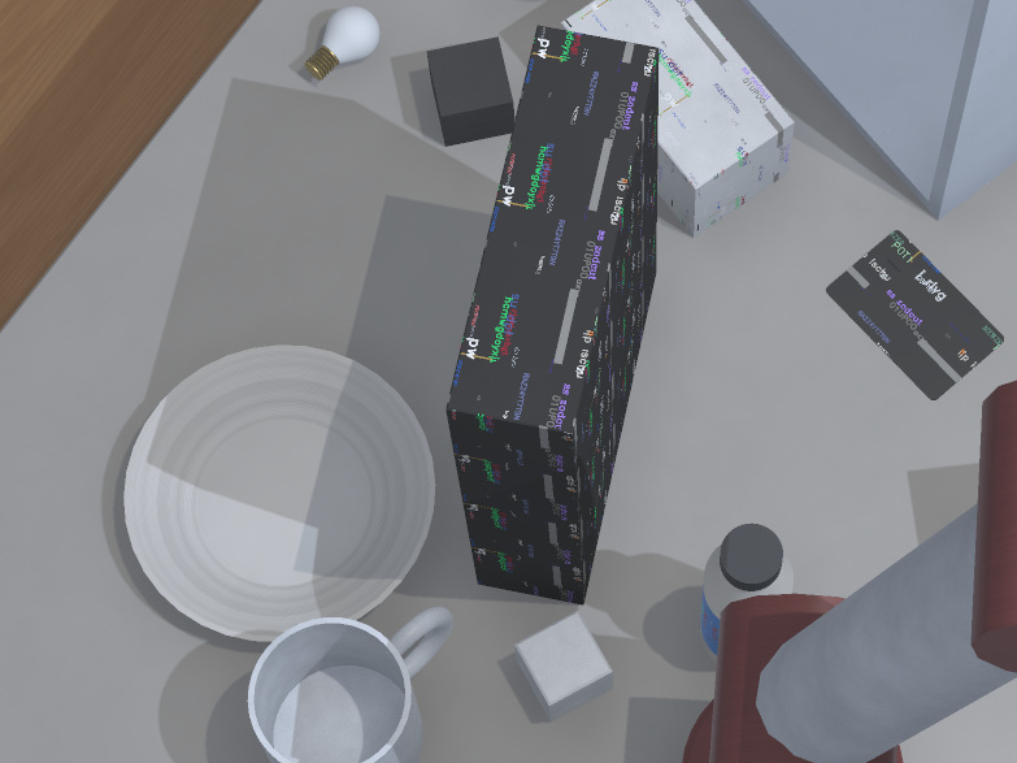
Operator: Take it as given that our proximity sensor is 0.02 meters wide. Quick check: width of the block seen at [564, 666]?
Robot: roughly 0.04 meters
